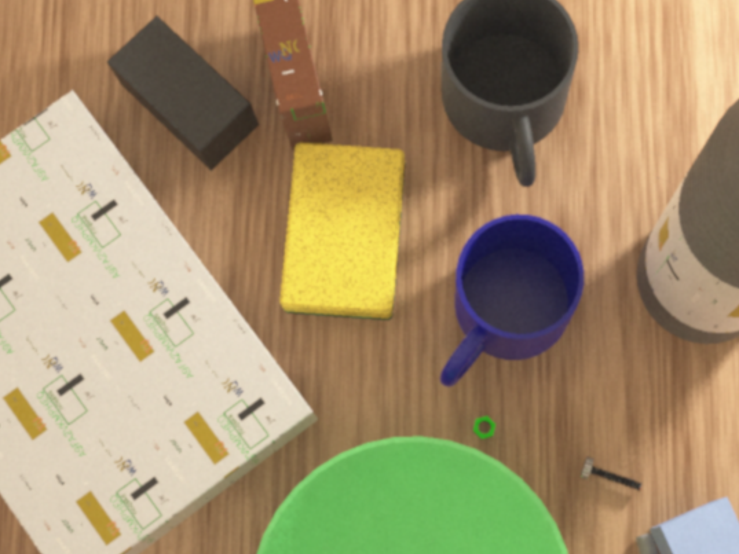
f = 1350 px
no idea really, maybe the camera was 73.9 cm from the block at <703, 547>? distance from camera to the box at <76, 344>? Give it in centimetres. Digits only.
82.2
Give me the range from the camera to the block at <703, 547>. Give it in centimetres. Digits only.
77.3
